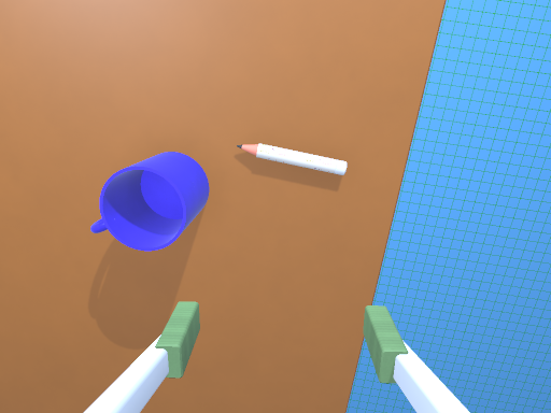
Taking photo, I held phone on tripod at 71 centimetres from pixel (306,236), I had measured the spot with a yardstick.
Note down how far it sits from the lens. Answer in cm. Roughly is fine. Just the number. 71
